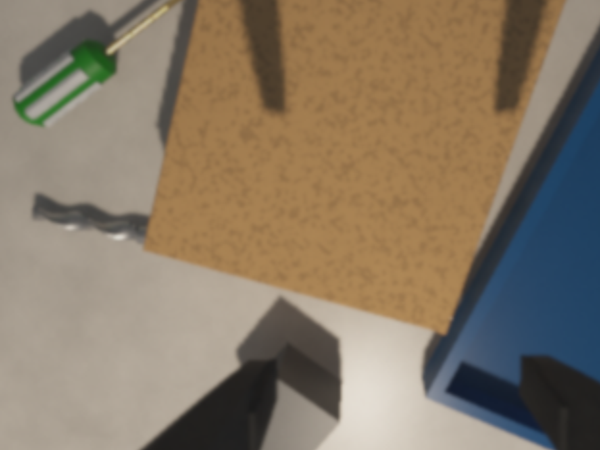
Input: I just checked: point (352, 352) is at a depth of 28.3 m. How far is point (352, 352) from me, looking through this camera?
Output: Roughly 28.3 centimetres. The 28.3 m figure must have the wrong number or unit.
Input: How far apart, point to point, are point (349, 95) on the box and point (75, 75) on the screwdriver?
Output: 11.7 centimetres
